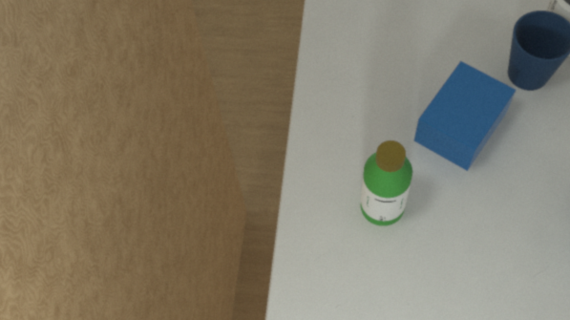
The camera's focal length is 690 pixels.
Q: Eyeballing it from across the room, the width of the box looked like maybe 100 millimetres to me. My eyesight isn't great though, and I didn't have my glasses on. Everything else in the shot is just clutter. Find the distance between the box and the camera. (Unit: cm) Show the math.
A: Actual size ≈ 7.9 cm
Endpoints: (436, 96), (492, 133)
Apparent size = √((492 - 436)² + (133 - 96)²) = 67 px
Depth = focal length × actual size / apparent size = 690 × 7.9 / 67 = 81.4 cm
